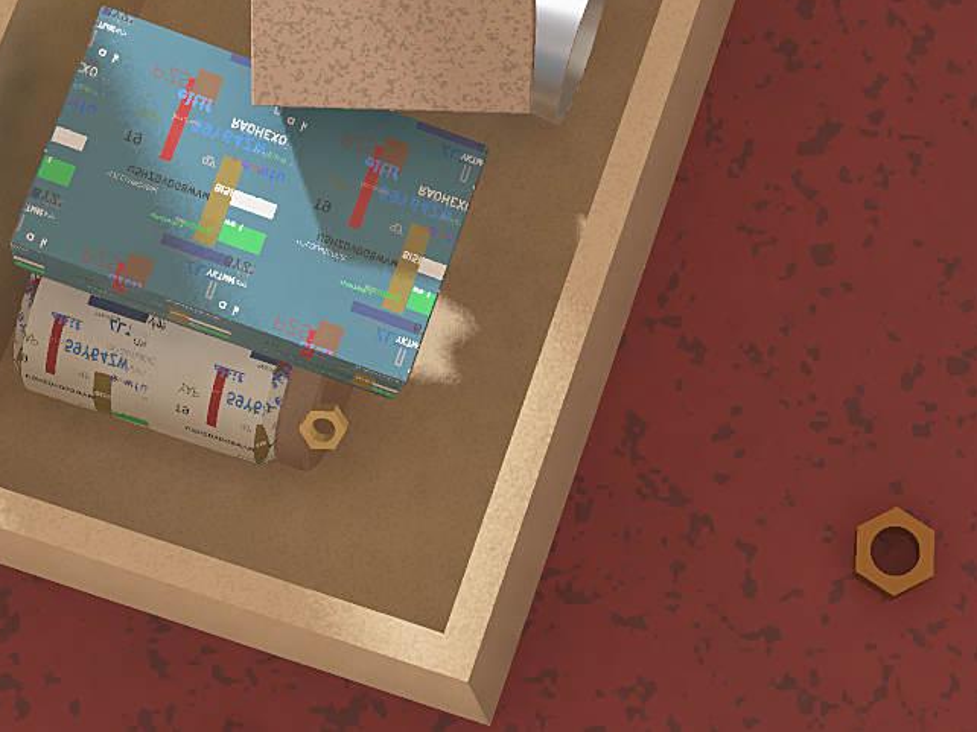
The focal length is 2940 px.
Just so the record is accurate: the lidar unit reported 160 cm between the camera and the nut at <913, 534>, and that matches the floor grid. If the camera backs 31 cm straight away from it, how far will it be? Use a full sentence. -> Going by the figure you gave, it's 191 cm.
